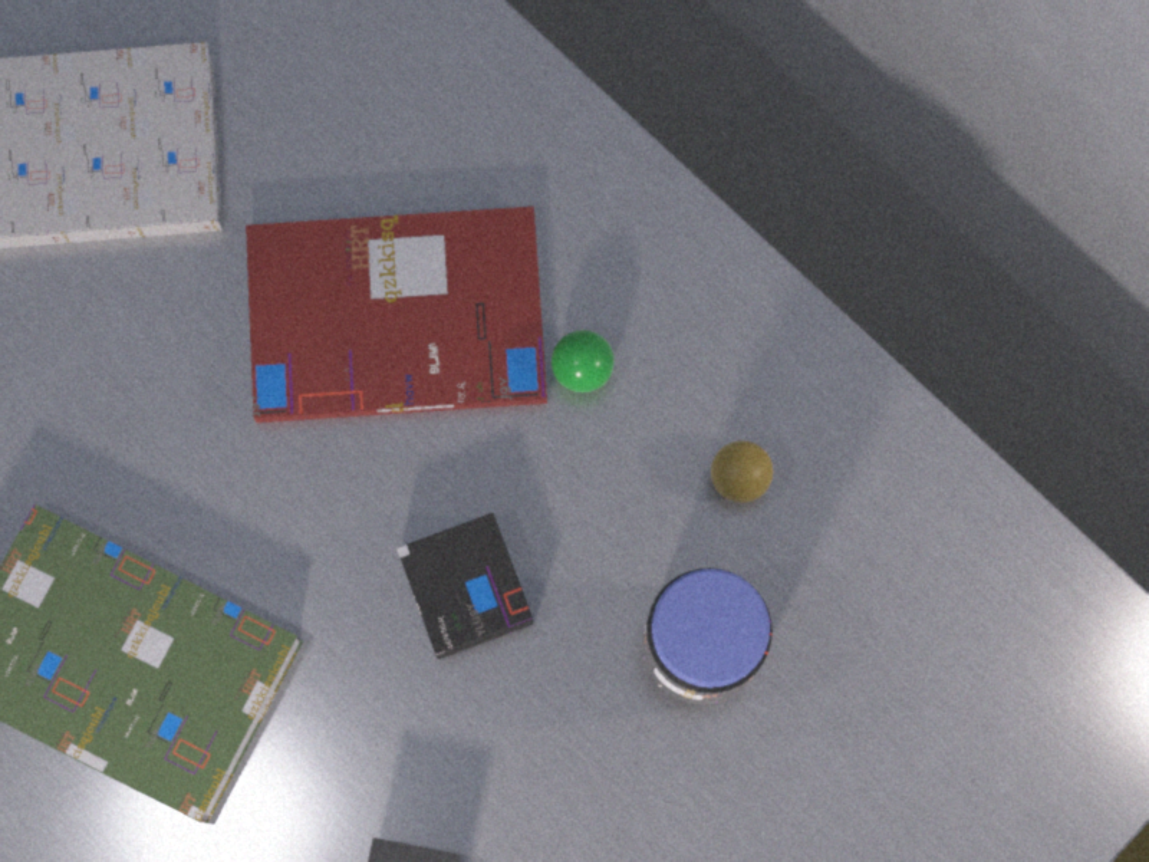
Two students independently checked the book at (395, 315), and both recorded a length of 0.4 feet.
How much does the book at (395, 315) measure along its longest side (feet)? 0.4 feet.
